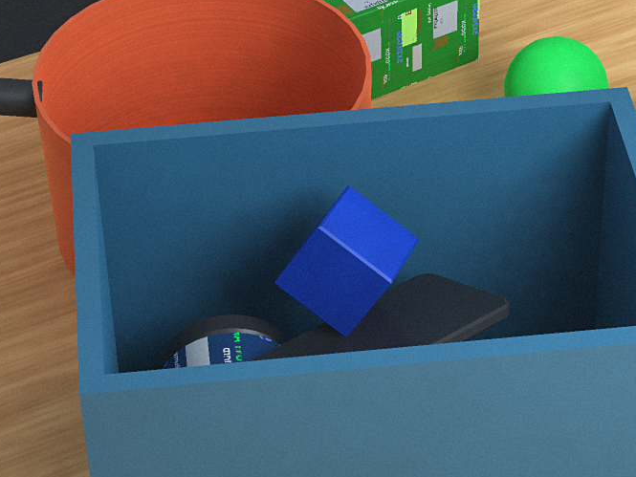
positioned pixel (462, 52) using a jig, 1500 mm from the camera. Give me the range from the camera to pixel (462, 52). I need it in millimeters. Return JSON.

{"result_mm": 1500}

